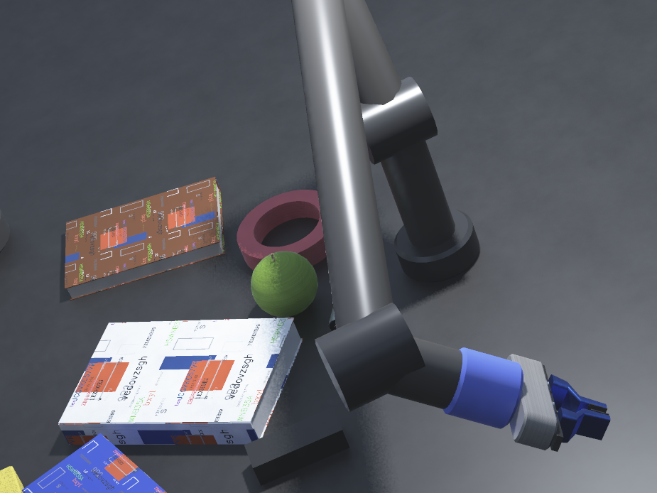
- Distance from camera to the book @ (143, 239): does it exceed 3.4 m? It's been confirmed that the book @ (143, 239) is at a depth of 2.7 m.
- no
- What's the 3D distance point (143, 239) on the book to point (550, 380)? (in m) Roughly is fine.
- 0.8 m
